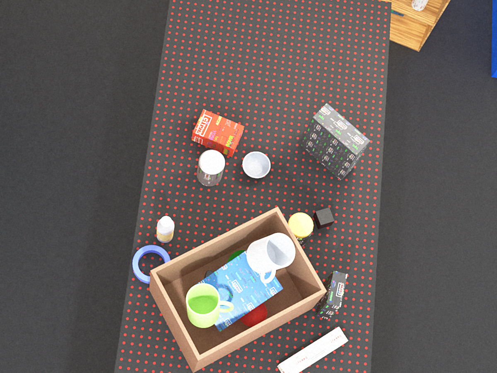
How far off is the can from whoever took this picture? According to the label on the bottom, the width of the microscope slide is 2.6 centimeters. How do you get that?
True span ~ 7.1 cm
Edges: (198, 165), (223, 170)
Span in pixels = sqrt((223 - 198)**2 + (170 - 165)**2) = 25 px
Focal length ~ 940 px
Depth = focal length * true span / span in pixels = 940 * 7.1 / 25 = 267.0 cm
